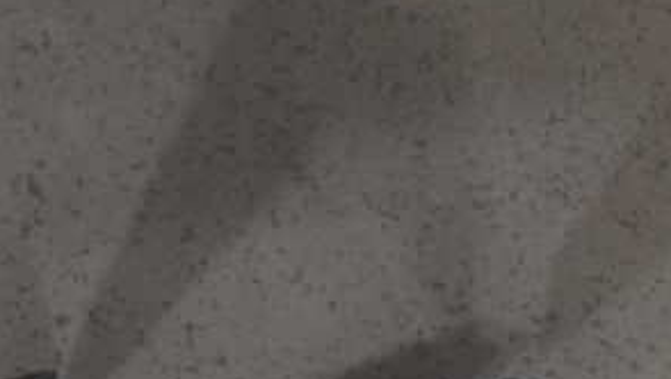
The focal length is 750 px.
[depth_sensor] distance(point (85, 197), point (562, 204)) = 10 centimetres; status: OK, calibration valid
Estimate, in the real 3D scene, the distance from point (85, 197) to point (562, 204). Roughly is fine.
10 centimetres
